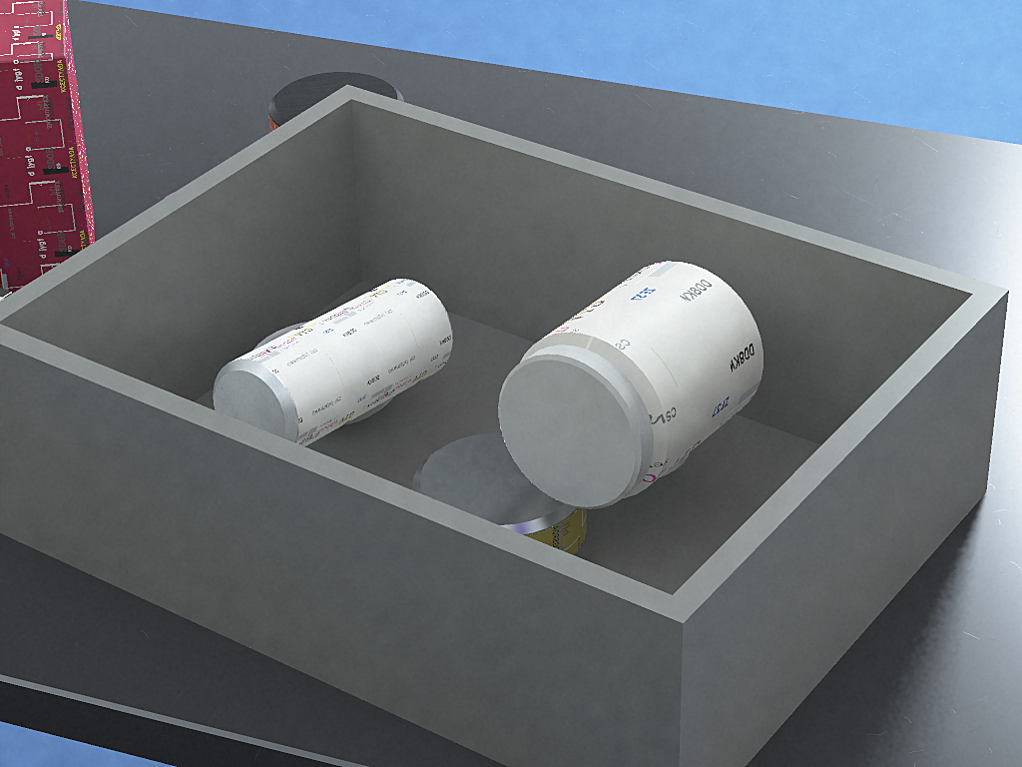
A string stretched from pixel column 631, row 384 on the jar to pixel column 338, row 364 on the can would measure 157mm.
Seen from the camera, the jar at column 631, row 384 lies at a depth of 1119mm.
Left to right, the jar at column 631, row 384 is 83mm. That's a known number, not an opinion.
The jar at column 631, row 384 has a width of 83mm.
